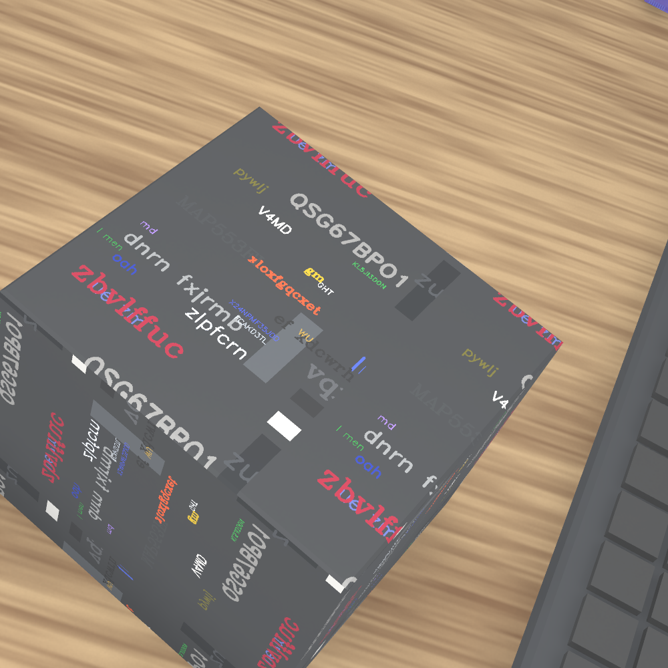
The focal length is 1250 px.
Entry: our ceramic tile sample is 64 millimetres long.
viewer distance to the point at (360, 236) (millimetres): 306
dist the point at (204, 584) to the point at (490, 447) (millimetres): 128
